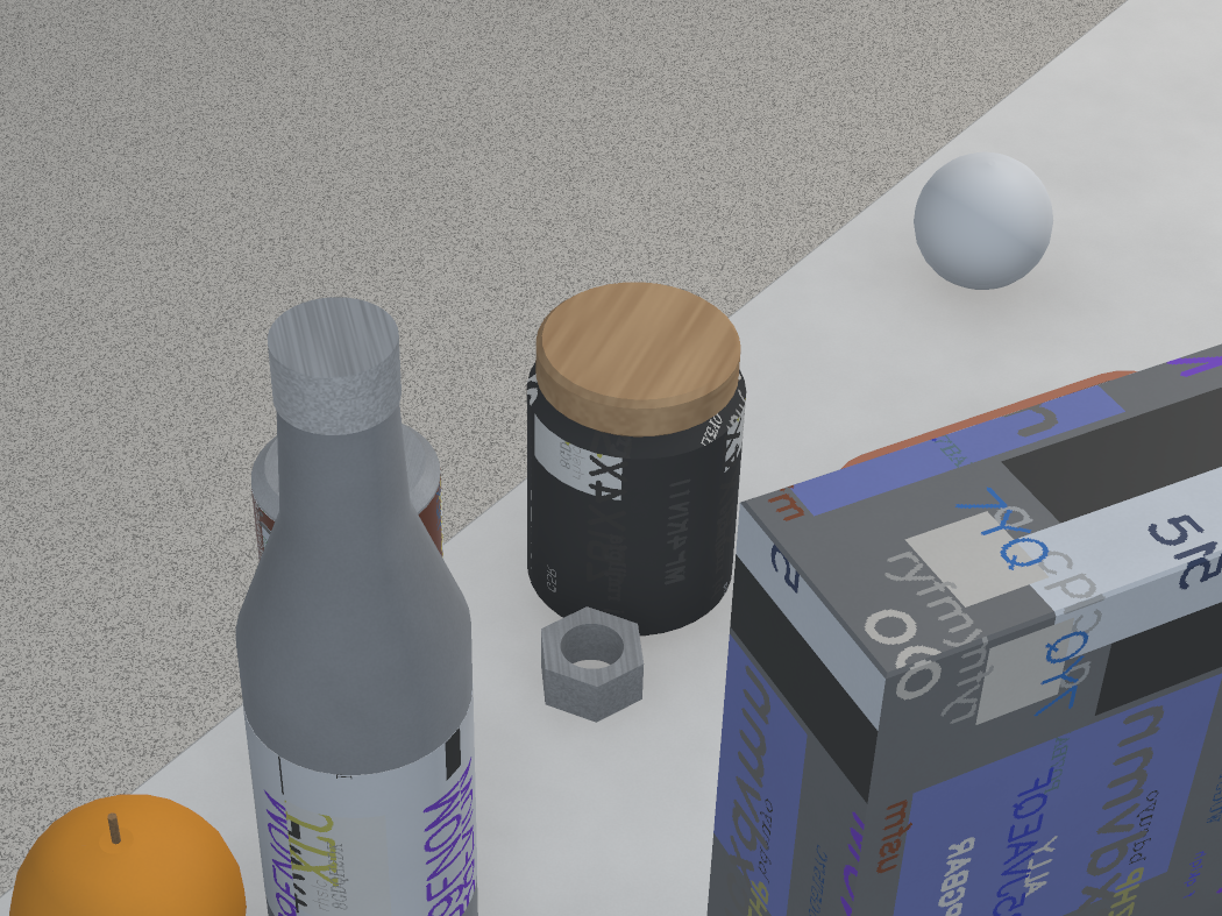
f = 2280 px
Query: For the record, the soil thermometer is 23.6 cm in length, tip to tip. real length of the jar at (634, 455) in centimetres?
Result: Around 11.3 cm, longest side.
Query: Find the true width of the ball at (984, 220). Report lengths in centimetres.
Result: The ball at (984, 220): about 5.4 cm.
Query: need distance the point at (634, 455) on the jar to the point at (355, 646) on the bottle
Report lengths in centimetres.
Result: approx 18.4 cm
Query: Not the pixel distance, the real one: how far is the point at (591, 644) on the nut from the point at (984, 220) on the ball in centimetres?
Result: Somewhere around 25.3 cm.
